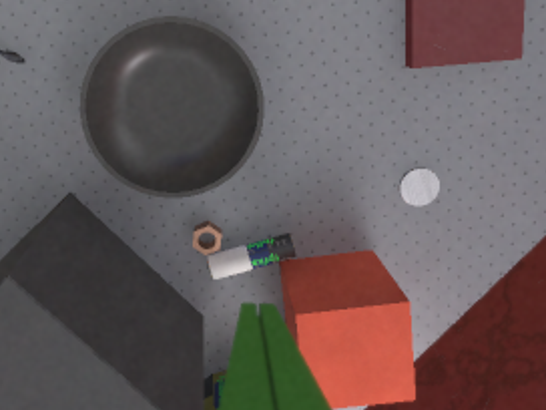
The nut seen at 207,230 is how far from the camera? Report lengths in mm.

Maybe 295 mm.

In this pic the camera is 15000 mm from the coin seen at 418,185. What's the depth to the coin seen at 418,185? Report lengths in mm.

About 309 mm, going by the photo. Is 15000 mm a typo?

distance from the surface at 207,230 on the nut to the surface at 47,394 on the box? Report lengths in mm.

roughly 118 mm

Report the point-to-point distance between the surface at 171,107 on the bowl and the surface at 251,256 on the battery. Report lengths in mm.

Somewhere around 96 mm.

